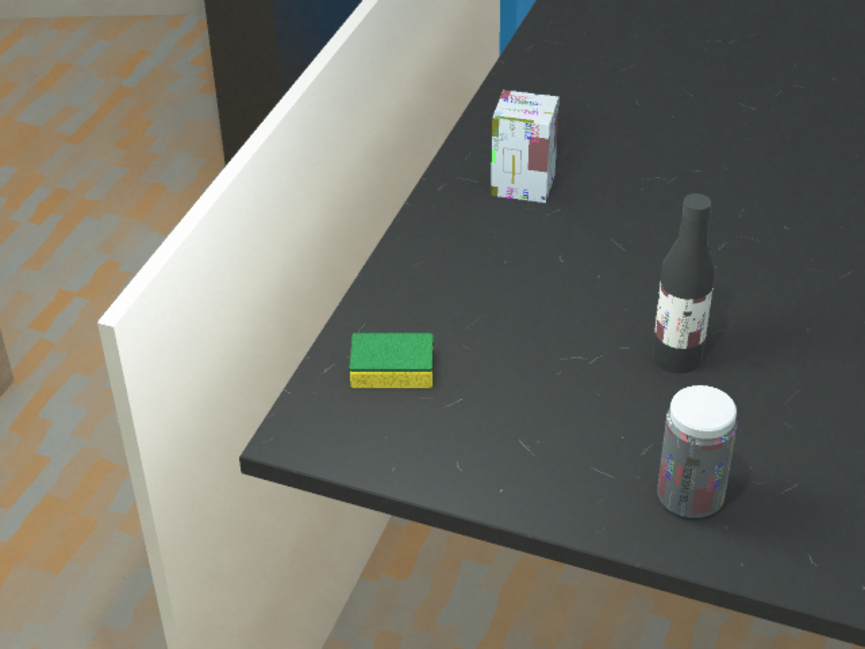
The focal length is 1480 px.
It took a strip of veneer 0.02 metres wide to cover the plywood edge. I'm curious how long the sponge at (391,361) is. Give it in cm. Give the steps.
Distance from the camera ≈ 173.1 cm
Edge pixels: (350, 361), (431, 361)
Apparent size = 431 - 350 = 81 px
Real size = distance from the camera × apparent size / focal length = 173.1 × 81 / 1480 = 9.5 cm
